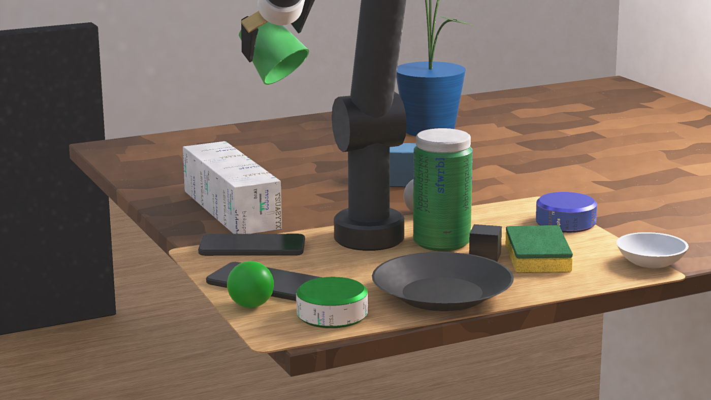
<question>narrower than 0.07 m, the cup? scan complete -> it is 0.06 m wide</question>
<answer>Yes</answer>
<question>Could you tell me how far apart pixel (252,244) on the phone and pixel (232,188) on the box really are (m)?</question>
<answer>It comes to 0.07 m.</answer>
